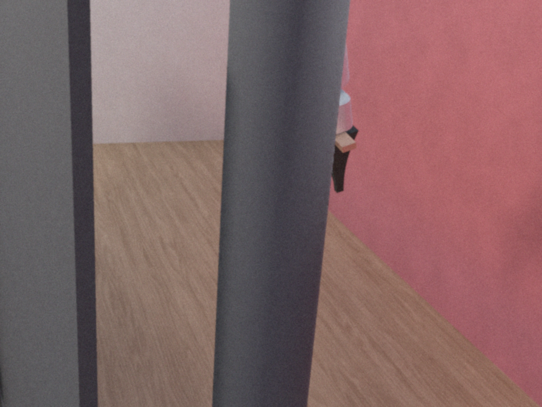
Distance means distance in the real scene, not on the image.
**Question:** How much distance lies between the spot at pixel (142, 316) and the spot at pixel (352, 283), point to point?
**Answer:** About 30.2 cm

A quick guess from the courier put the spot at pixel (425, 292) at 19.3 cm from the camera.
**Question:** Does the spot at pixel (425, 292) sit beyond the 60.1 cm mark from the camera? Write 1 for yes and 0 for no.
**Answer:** 1

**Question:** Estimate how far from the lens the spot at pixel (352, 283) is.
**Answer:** About 101.6 cm

